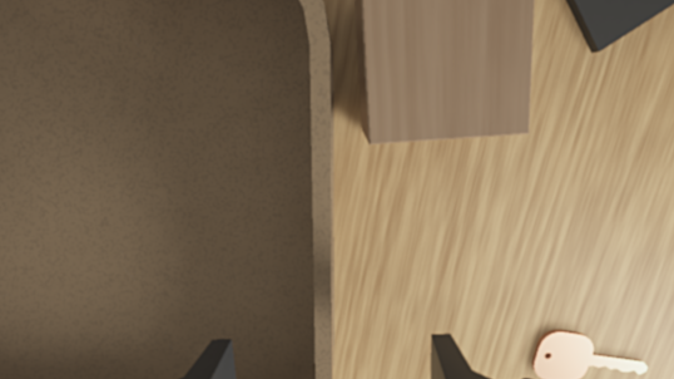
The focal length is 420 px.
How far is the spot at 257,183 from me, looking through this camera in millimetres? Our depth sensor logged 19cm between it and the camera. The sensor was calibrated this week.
That's 190 millimeters.
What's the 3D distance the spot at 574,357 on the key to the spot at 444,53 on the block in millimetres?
176 millimeters
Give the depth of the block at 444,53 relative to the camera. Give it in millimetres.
The camera is 128 millimeters from the block at 444,53.
